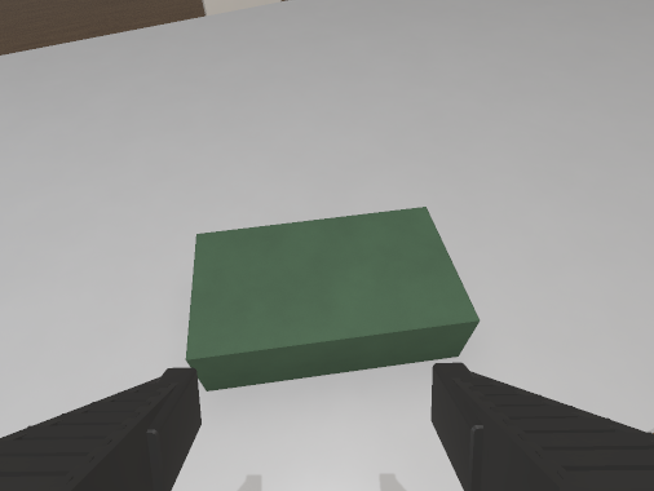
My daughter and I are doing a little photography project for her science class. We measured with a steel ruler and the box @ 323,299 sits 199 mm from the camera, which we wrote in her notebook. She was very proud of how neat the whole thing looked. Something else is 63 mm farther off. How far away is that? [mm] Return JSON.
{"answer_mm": 262}

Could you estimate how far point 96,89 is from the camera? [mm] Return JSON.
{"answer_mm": 433}

